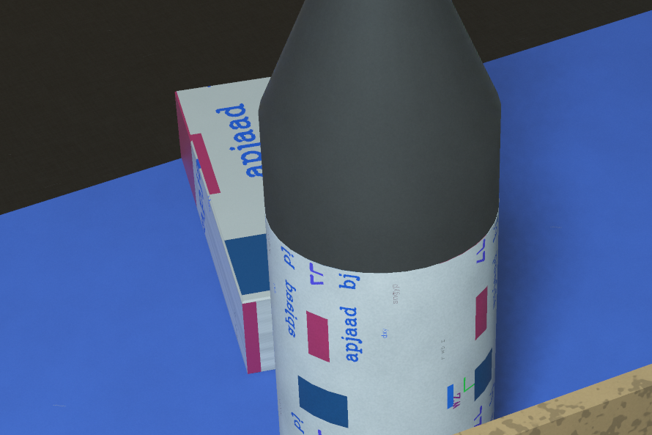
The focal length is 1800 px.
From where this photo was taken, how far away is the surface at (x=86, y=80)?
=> 2.258 metres.
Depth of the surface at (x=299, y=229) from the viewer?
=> 0.557 metres.
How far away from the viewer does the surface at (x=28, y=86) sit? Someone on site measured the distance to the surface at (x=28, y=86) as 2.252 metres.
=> 2.252 metres.
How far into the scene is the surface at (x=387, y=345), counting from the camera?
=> 0.571 metres.
